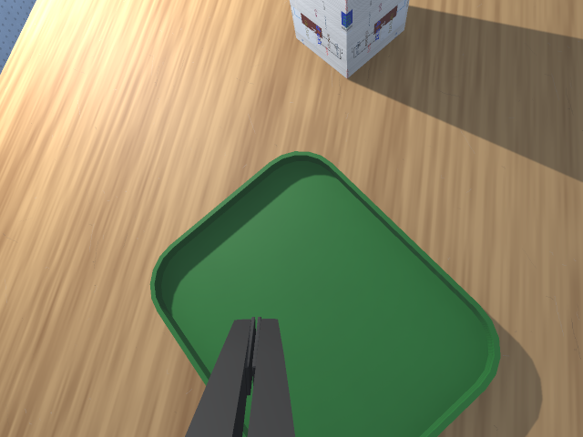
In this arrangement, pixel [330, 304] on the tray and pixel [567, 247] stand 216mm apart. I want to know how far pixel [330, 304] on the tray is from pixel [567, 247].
216mm.
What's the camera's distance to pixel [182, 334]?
About 343mm.
